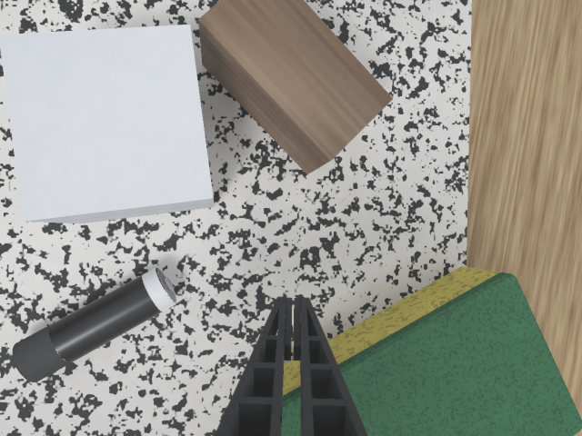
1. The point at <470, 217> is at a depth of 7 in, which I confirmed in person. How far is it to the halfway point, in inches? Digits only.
3.5
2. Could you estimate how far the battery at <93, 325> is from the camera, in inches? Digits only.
5.4
